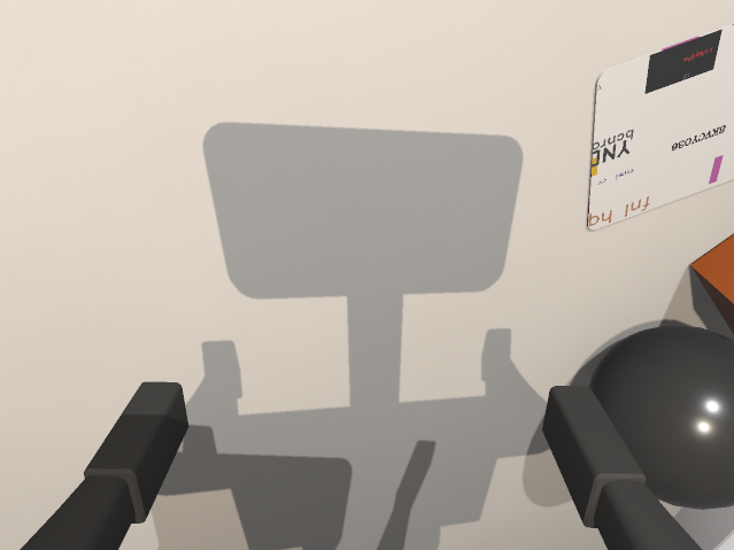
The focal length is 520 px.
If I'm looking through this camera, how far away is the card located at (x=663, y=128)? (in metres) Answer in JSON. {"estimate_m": 0.149}
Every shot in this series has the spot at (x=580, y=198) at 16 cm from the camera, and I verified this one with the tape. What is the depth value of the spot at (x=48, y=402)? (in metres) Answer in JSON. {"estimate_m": 0.16}
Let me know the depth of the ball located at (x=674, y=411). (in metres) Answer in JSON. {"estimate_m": 0.172}
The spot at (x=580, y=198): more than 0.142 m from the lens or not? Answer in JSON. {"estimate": true}
